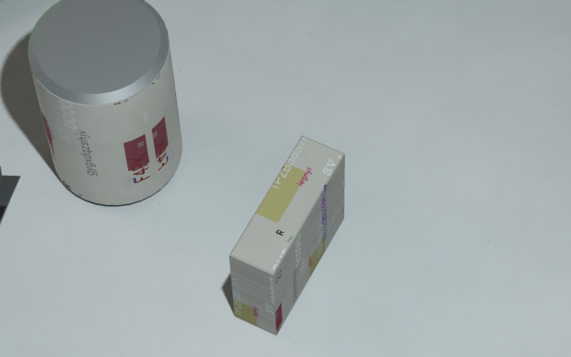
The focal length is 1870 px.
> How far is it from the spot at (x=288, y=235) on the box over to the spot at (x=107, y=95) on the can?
About 117 millimeters
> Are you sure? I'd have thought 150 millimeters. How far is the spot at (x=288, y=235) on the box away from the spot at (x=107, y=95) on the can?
About 117 millimeters
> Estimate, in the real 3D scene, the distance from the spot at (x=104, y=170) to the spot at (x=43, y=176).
About 61 millimeters
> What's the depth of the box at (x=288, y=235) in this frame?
About 960 millimeters
